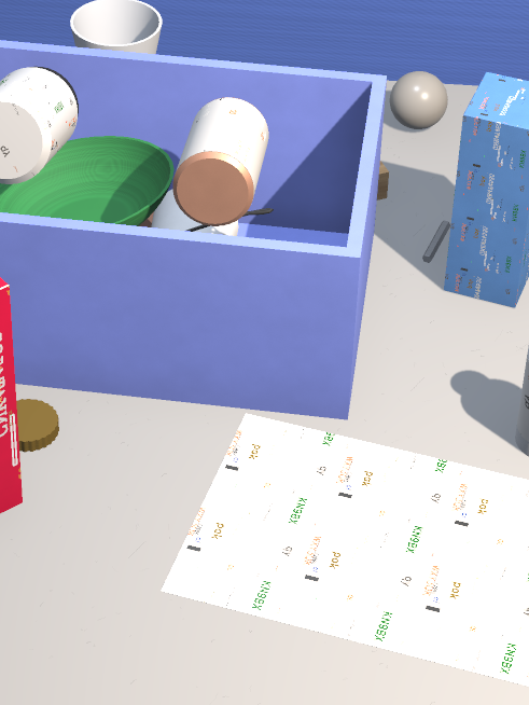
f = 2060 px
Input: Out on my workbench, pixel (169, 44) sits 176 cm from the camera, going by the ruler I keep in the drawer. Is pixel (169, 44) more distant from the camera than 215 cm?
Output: nope
